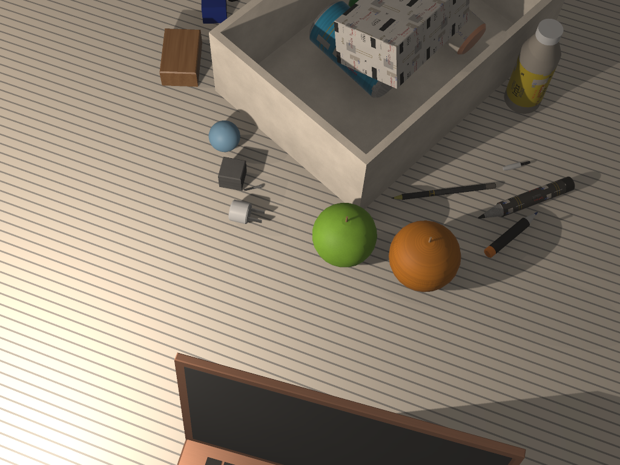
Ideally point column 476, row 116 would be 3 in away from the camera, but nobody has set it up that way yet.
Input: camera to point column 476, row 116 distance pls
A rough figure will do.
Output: Point column 476, row 116 is at a depth of 47 in.
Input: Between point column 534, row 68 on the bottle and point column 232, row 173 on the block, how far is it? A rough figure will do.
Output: Measured in 3D, the distance from point column 232, row 173 on the block to point column 534, row 68 on the bottle is 15 in.
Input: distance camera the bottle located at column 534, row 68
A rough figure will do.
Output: The distance between the lens and the bottle located at column 534, row 68 is 44 in.
